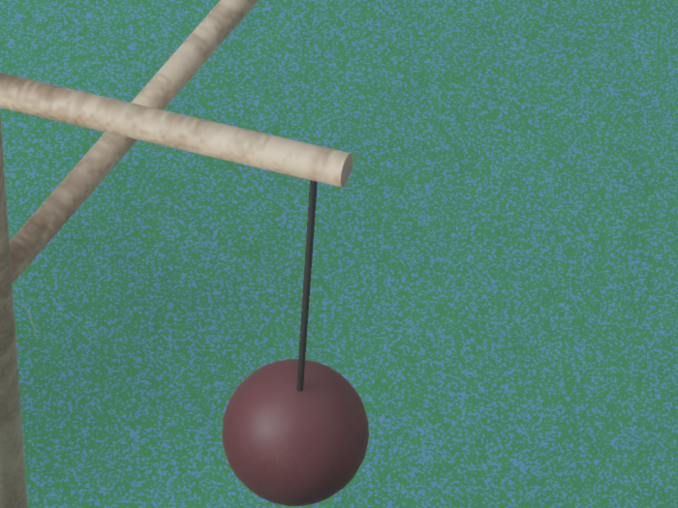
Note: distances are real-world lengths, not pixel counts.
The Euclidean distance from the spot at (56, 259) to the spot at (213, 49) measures 30 centimetres.
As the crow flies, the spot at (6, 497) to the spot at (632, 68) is 45 centimetres.
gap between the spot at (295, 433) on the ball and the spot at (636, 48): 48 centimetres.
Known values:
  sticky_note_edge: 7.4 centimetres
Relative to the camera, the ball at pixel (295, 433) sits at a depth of 62 centimetres.
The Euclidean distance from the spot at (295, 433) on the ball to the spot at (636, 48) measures 48 centimetres.
